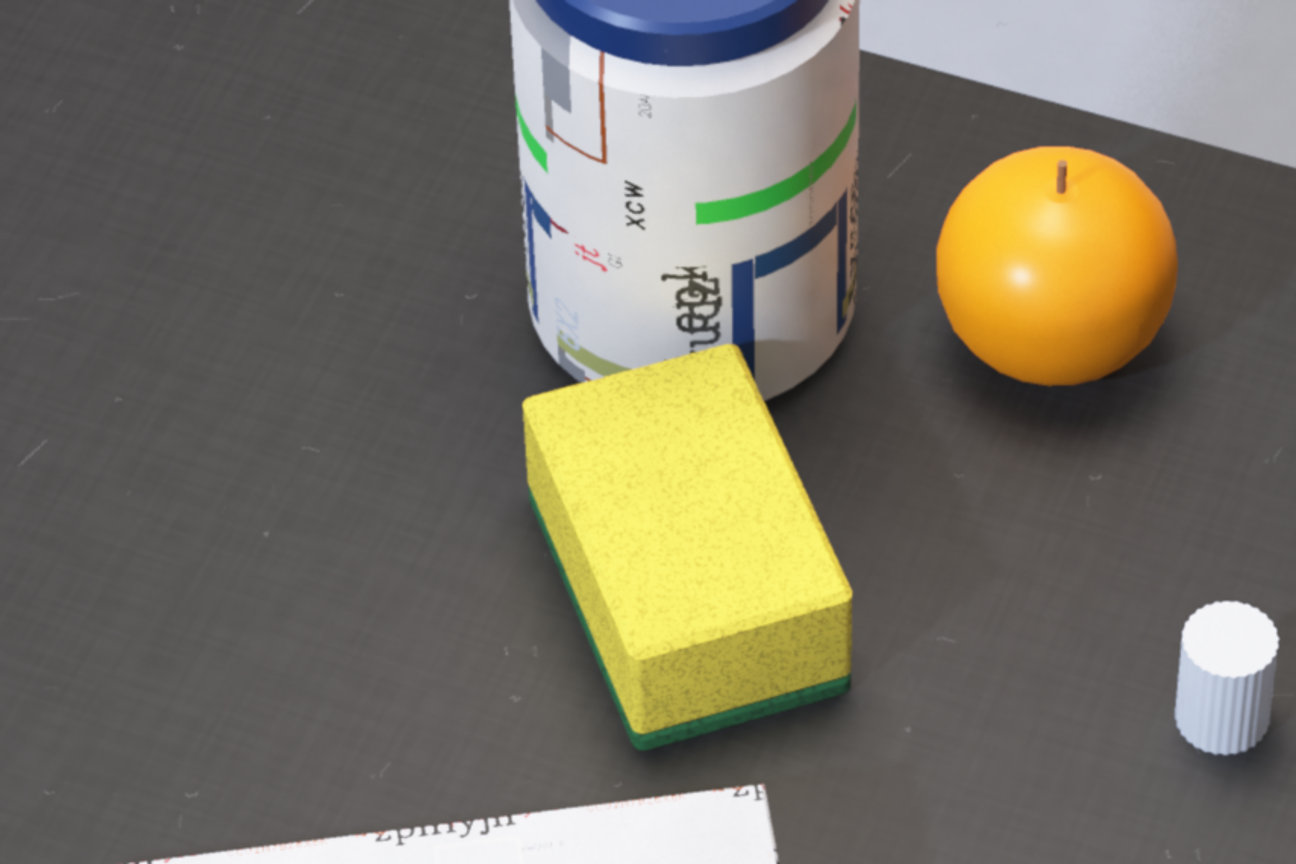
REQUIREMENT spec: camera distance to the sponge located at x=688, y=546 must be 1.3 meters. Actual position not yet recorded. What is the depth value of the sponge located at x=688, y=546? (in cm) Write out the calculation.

Physical span ~ 9.5 cm
Endpoints: (617, 373), (762, 716)
Apparent span = sqrt((762 - 617)**2 + (716 - 373)**2) = 372 px
Focal length ~ 5240 px
Distance = focal length * physical span / apparent span = 5240 * 9.5 / 372 = 133.8 cm
